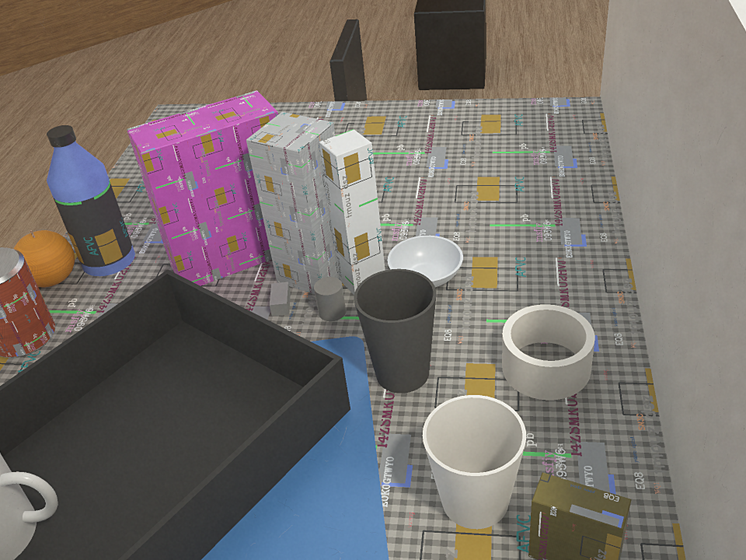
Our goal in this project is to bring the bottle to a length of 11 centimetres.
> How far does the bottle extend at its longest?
19.7 centimetres
